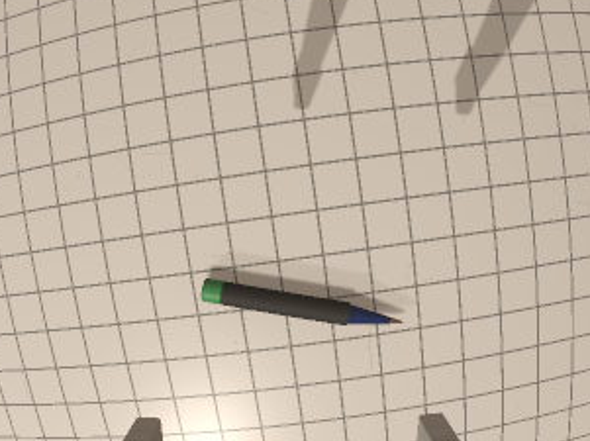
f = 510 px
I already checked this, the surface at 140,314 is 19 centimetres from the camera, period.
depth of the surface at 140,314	19 centimetres.
